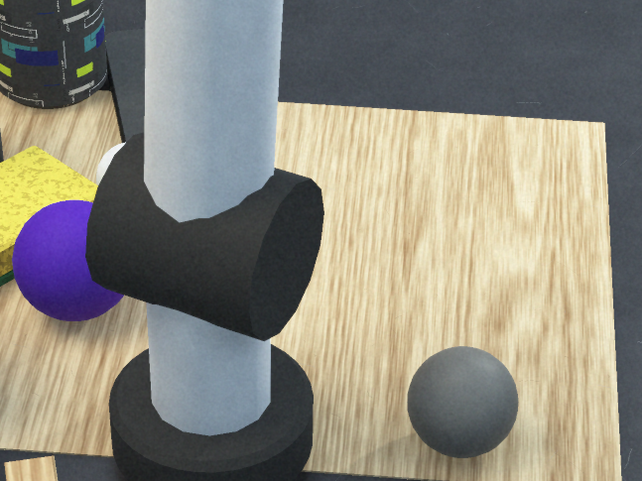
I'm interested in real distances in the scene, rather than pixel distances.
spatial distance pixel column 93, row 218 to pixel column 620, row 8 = 22.5 in
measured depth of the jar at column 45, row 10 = 46 in
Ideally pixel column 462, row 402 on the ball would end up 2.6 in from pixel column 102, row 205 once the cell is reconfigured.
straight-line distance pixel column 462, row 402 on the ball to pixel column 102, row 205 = 8.1 in
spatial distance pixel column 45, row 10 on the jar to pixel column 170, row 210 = 13.6 in
